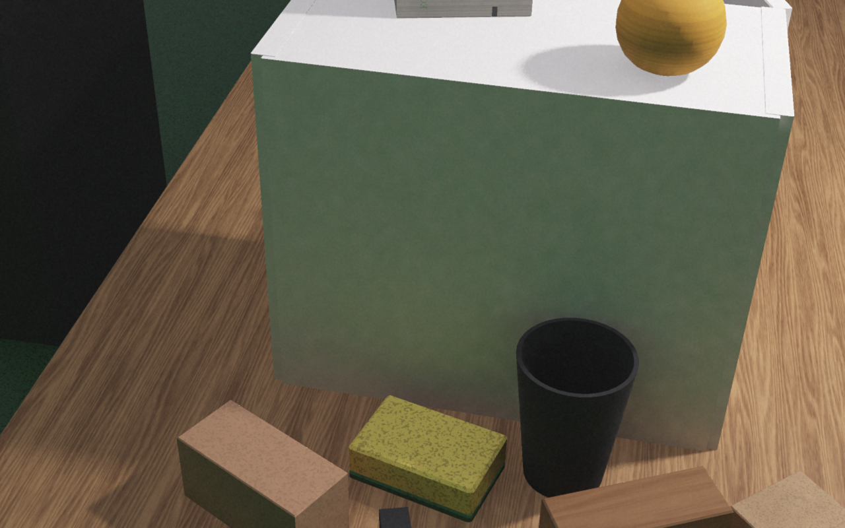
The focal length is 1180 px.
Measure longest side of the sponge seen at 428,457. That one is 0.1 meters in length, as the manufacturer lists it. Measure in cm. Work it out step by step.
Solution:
Physical span ~ 10.0 cm, as given
No estimate is needed, so the answer is 10.0 cm.
